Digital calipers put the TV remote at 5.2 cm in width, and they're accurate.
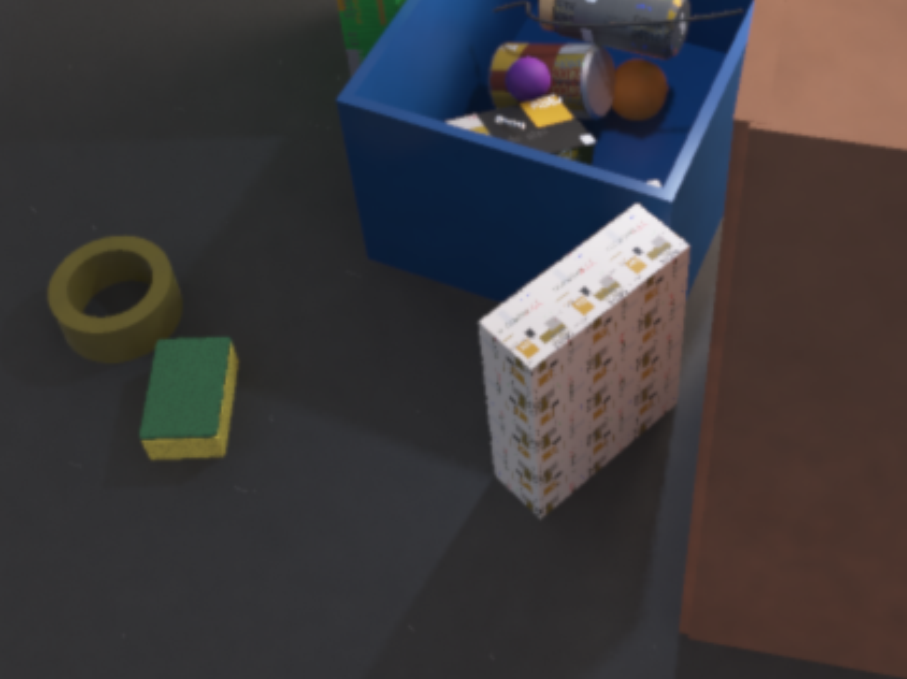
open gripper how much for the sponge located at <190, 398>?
7 cm
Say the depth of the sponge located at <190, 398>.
123 cm
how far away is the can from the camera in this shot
140 cm
